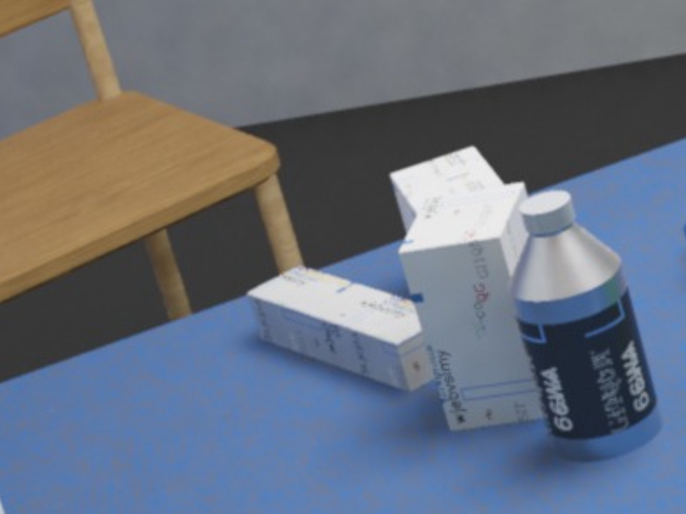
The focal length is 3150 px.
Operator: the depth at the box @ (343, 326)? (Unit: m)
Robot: The box @ (343, 326) sits 2.03 m from the camera.
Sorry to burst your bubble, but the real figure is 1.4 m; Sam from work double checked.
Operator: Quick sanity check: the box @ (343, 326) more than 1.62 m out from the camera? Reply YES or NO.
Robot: NO
